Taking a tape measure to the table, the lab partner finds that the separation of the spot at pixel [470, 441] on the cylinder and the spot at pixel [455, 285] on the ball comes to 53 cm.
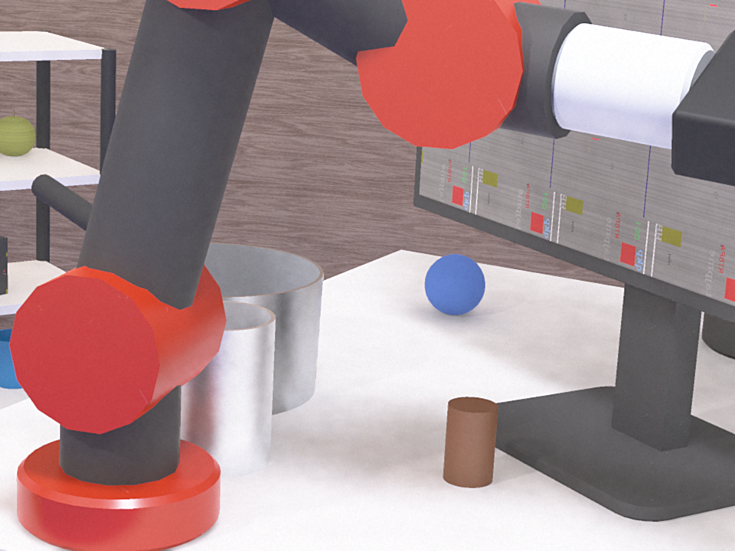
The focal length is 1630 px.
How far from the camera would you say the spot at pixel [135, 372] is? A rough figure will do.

121 cm

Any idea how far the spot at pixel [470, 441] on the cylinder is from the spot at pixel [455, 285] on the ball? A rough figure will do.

53 cm

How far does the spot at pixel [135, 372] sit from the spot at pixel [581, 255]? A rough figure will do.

51 cm

